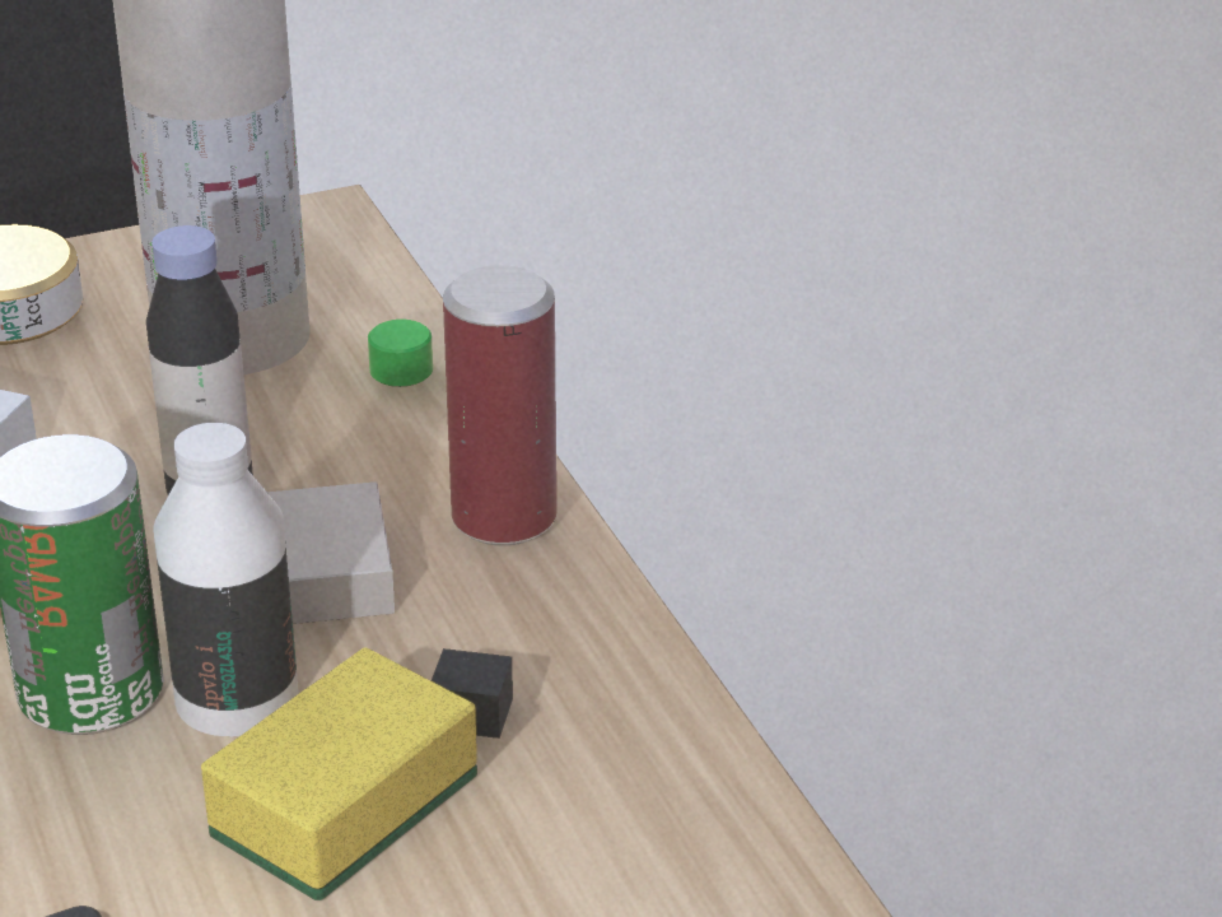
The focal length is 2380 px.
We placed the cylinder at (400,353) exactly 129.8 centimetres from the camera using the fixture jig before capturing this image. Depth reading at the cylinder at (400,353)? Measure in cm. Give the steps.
Depth = 129.8 cm, as given
So the depth is 129.8 cm.
